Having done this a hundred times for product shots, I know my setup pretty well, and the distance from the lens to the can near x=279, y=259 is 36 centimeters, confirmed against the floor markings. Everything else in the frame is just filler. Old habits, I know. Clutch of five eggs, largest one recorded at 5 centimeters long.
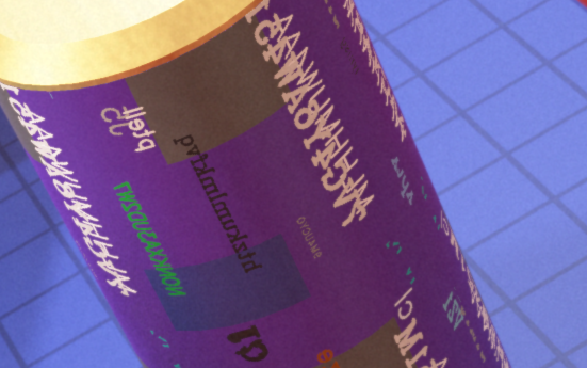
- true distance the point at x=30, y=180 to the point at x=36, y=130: 23 centimeters
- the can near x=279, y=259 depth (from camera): 36 centimeters
